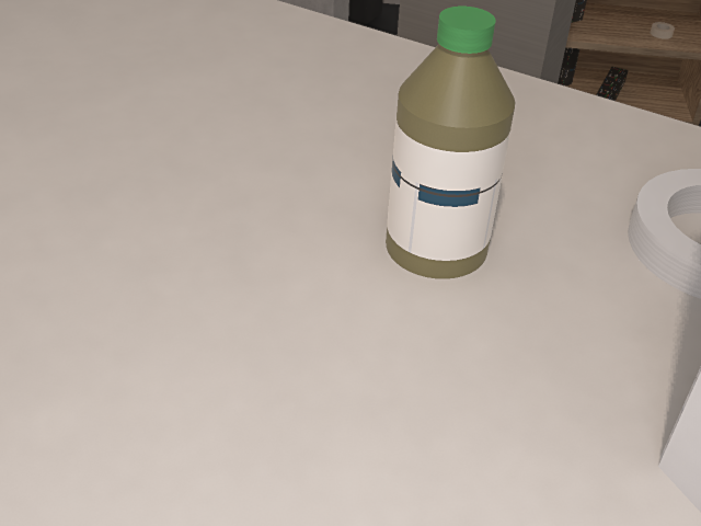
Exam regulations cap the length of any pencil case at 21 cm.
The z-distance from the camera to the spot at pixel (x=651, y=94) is 229 cm.
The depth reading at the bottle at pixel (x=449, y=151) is 47 cm.
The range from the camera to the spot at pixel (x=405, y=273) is 54 cm.
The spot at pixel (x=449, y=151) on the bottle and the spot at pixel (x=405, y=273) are 9 cm apart.
